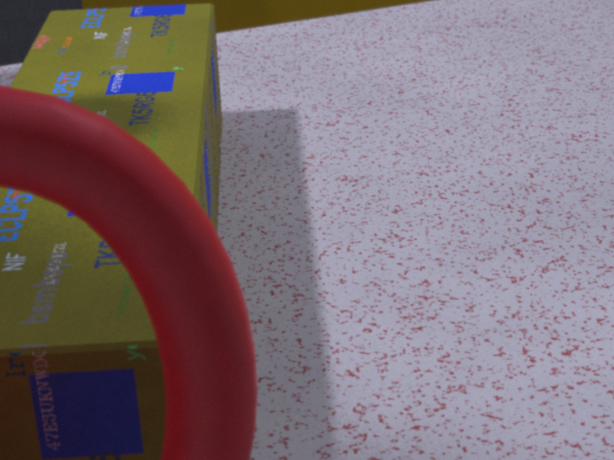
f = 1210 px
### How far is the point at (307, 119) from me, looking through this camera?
about 363 millimetres

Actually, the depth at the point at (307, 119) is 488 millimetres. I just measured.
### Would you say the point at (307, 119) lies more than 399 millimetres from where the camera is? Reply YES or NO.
YES

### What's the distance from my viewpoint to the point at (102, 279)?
about 260 millimetres

